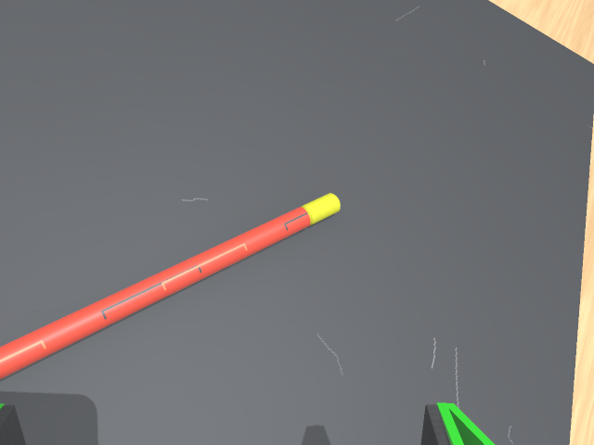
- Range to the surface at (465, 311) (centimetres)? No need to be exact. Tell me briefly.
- The z-distance from the camera to the surface at (465, 311) is 19 centimeters.
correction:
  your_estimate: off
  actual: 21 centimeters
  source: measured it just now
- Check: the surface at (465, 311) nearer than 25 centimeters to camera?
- yep
